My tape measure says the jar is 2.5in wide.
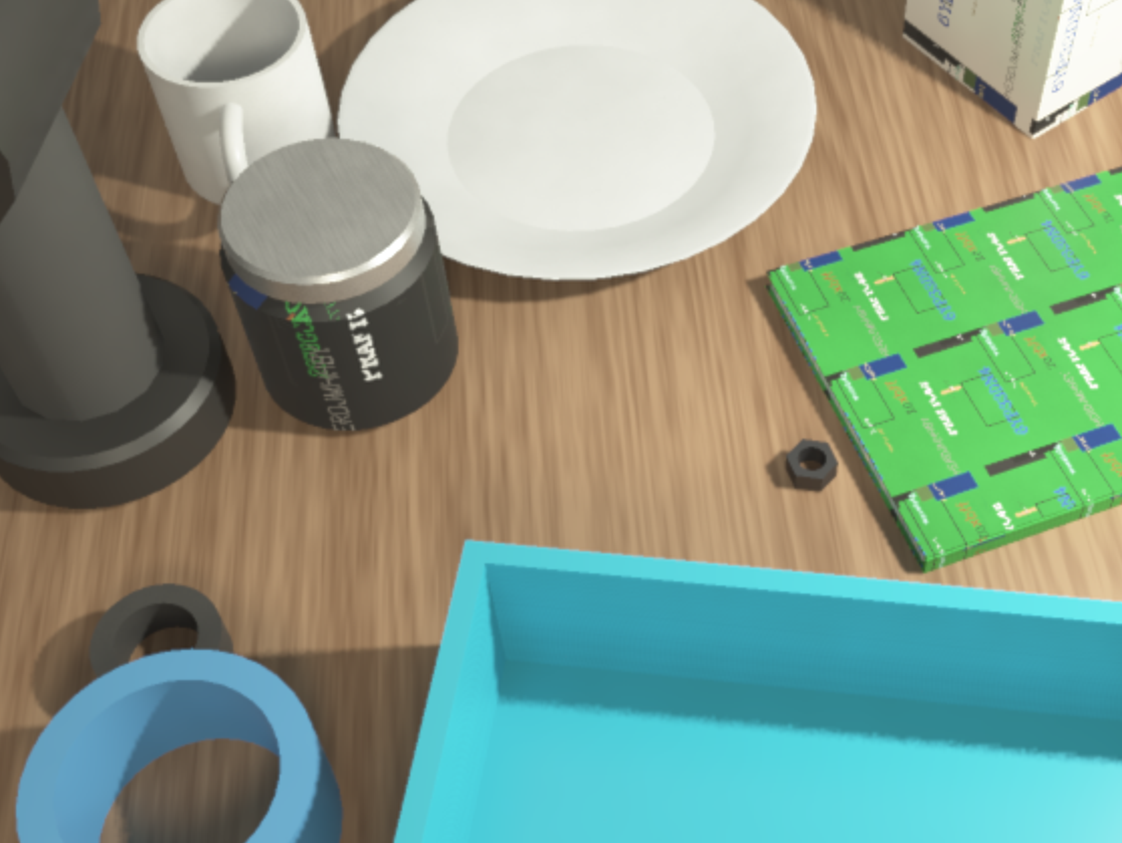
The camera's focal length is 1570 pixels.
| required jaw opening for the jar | 2.5in |
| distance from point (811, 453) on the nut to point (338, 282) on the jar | 6.3in |
